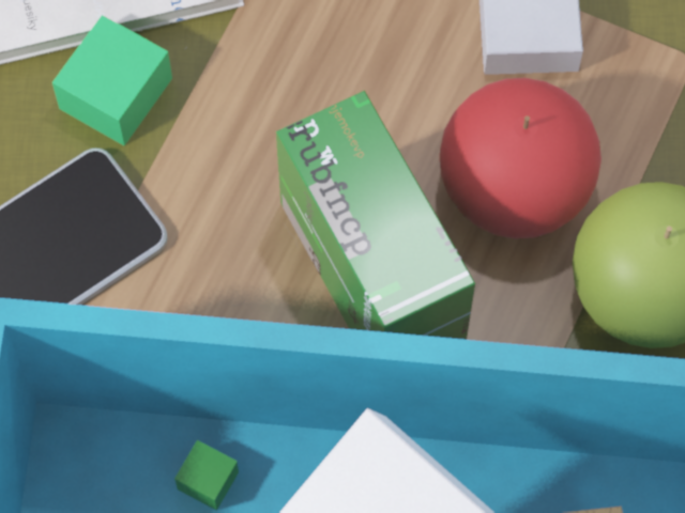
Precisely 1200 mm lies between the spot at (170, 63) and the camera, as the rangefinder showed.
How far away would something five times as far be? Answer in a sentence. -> Going by the figure you gave, it's 6000 mm.
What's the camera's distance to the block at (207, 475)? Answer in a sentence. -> Seen from the camera, the block at (207, 475) lies at a depth of 1089 mm.
